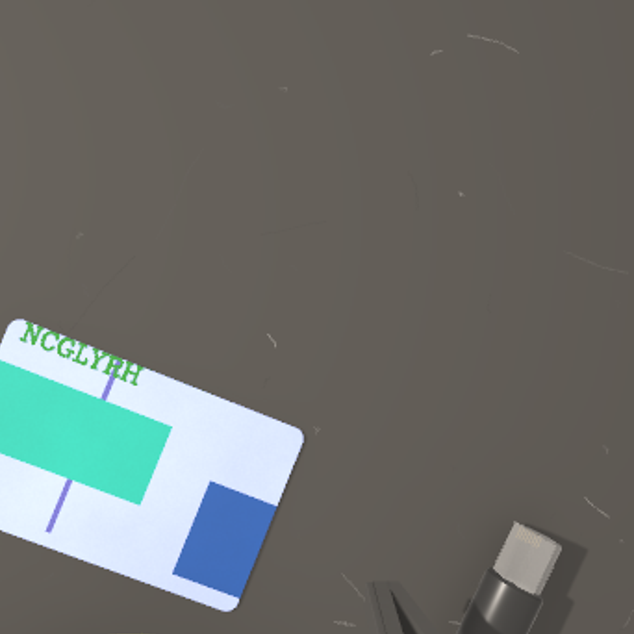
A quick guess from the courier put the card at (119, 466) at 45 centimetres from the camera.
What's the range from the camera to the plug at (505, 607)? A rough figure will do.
19 centimetres

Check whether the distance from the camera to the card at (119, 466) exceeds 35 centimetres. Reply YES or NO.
NO

